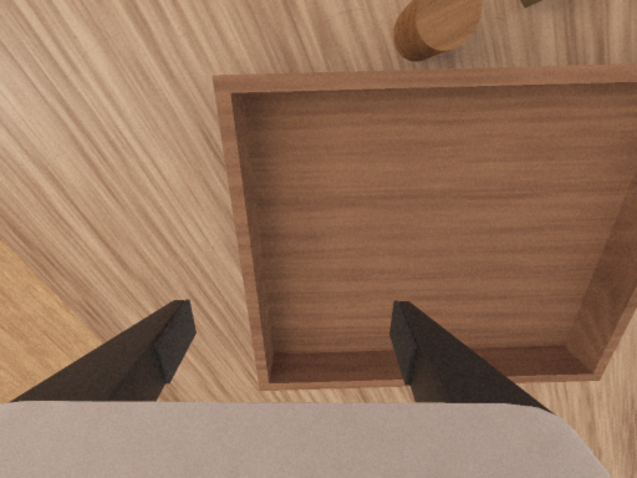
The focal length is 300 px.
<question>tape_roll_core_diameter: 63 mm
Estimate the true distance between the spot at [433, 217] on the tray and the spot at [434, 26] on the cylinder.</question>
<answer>108 mm.</answer>
